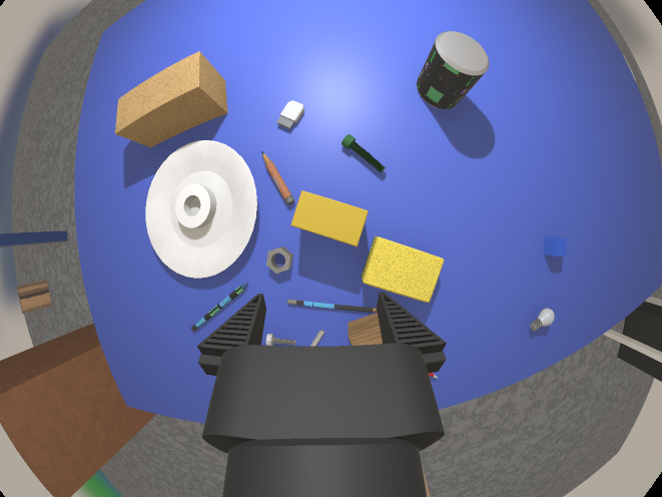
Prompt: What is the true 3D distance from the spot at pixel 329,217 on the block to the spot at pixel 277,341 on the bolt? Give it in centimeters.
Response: 20 cm.

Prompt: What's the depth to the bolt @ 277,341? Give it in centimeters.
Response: 34.8 cm.

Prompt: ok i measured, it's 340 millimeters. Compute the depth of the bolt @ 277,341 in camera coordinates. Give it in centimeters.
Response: 34 cm.

